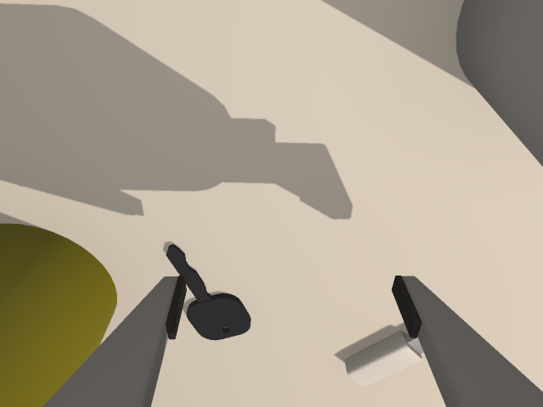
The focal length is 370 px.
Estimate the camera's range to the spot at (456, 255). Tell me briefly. It's about 15.7 cm away.
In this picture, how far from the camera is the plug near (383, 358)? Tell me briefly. About 18 cm.
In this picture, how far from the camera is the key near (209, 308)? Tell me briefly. Its depth is about 17 cm.
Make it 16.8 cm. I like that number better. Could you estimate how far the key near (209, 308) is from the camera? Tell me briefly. The key near (209, 308) sits about 17 cm away.
